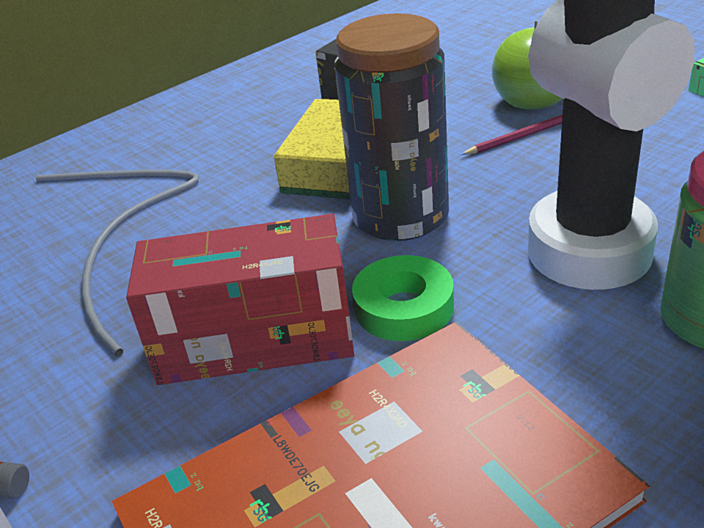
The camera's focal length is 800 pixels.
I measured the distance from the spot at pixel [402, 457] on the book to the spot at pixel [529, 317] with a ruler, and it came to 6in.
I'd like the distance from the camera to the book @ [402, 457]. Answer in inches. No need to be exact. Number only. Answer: 17
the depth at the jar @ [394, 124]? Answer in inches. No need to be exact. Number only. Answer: 22
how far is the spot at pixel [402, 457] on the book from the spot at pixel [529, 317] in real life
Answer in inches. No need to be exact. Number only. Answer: 6
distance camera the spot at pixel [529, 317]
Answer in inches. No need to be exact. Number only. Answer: 21
